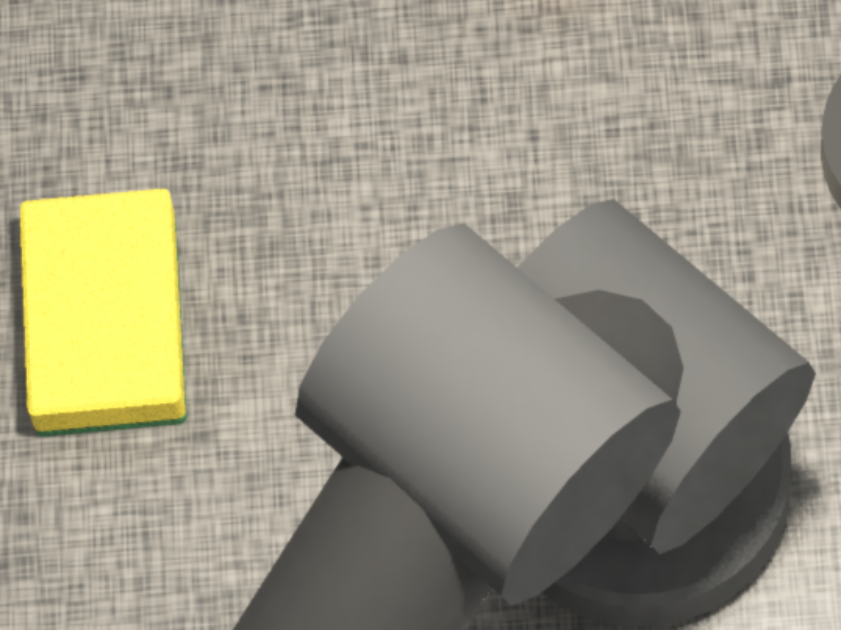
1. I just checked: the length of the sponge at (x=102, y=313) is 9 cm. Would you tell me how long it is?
9 cm
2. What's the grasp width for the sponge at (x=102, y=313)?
About 6 cm
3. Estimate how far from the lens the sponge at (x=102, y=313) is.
About 173 cm
